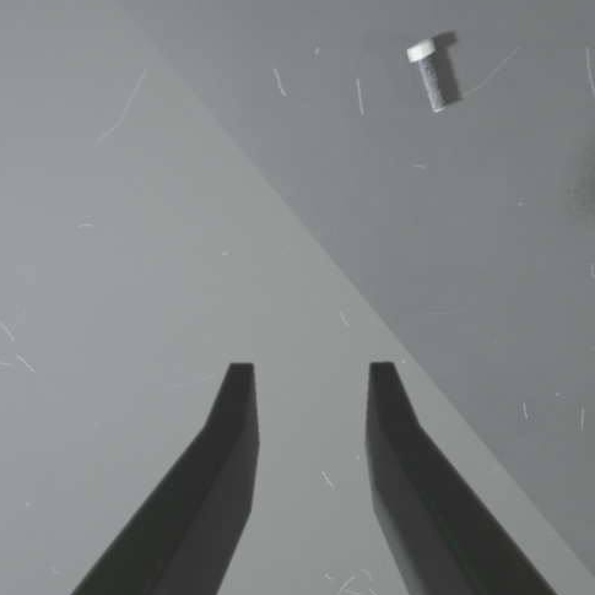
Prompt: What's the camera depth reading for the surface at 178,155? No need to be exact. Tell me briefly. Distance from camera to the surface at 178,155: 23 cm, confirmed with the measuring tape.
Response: Depth: 23 cm.

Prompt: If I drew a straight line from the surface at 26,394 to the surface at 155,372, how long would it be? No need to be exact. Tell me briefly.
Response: I get 8 cm.

